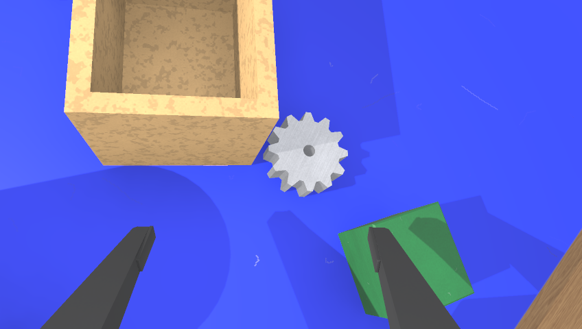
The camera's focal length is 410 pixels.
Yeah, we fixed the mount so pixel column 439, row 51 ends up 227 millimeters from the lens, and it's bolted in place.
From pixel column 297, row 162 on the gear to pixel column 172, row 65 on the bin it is 72 millimeters.
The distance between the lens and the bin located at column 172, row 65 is 184 millimeters.
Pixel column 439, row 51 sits 227 millimeters from the camera.
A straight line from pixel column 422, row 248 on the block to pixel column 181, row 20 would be 146 millimeters long.
